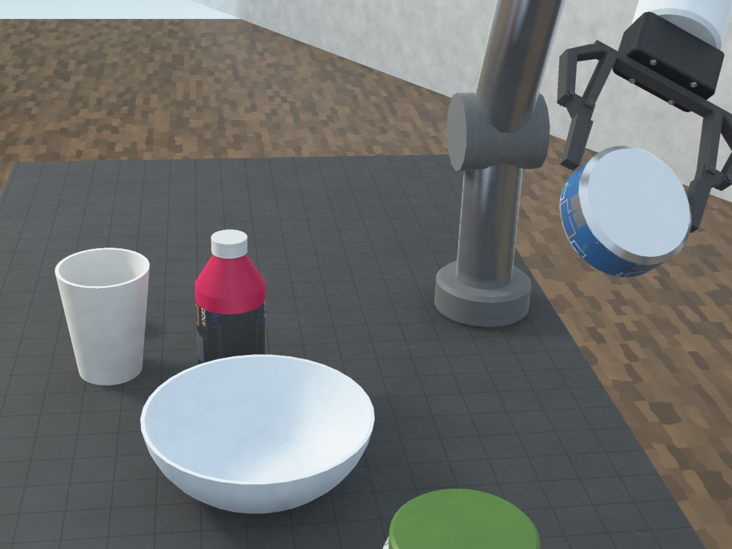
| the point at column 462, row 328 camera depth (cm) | 108 |
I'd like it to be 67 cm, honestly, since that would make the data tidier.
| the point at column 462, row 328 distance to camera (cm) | 108 |
